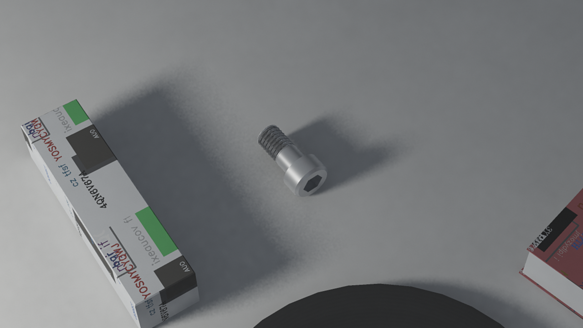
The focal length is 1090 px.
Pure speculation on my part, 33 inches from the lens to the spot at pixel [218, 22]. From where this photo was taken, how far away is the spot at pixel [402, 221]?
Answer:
About 32.1 inches.
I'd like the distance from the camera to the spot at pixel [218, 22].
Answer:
About 36.6 inches.
